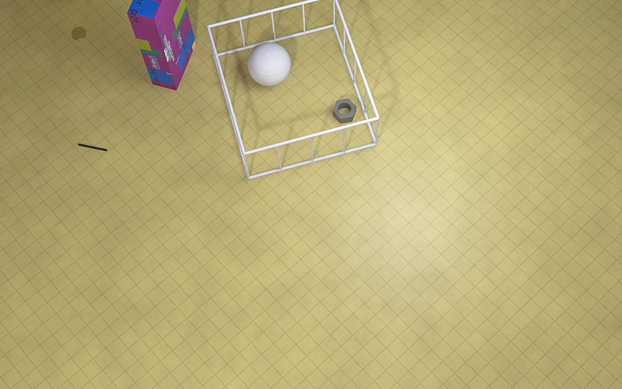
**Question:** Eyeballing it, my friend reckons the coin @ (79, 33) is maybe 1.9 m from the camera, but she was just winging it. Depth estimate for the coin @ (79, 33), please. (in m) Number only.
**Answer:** 1.49

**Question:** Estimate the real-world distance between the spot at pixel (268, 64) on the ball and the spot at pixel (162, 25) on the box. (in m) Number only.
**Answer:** 0.17

